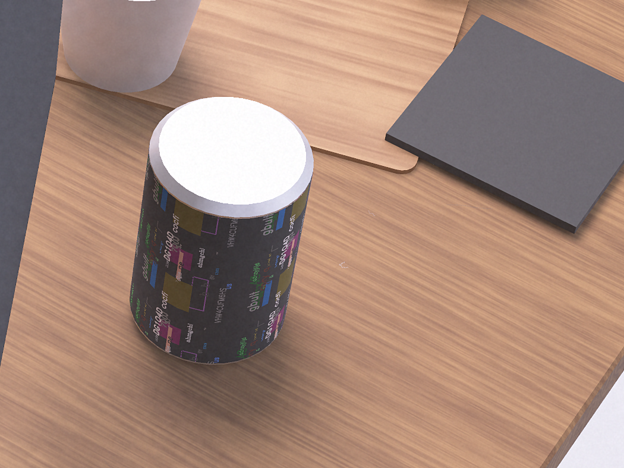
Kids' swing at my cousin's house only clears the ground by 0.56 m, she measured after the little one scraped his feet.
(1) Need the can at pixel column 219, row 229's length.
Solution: 0.13 m or so.
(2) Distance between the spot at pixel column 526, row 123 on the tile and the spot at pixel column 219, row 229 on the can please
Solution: 0.25 m or so.
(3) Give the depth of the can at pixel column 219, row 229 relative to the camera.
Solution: I'd say 1.27 m.
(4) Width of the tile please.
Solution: 0.11 m or so.
